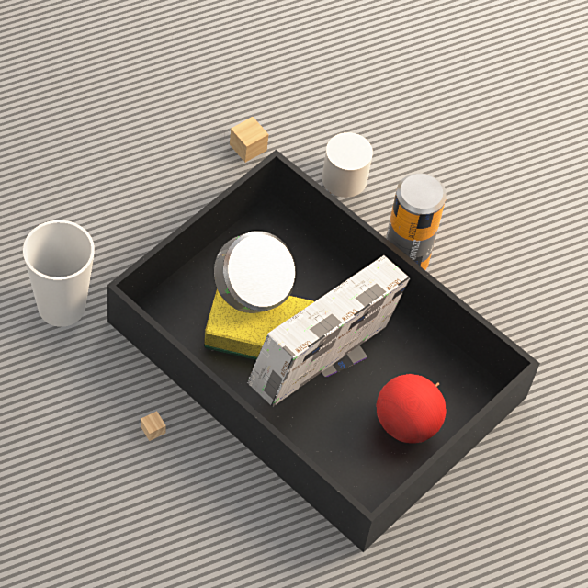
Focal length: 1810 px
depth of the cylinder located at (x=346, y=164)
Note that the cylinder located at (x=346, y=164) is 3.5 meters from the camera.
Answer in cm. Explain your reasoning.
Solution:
Distance from the camera = 350.0 cm, as given
There's nothing to calculate: the depth is 350.0 cm.
